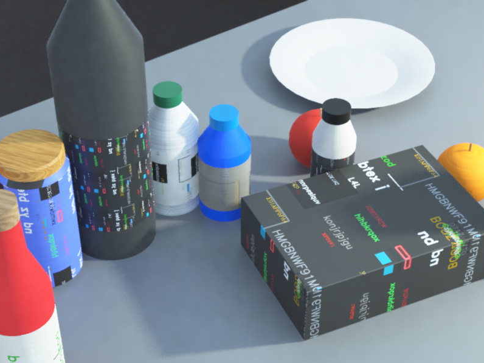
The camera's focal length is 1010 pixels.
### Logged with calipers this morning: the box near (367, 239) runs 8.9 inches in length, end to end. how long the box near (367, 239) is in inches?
8.9

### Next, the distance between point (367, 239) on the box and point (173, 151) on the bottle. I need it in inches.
8.7

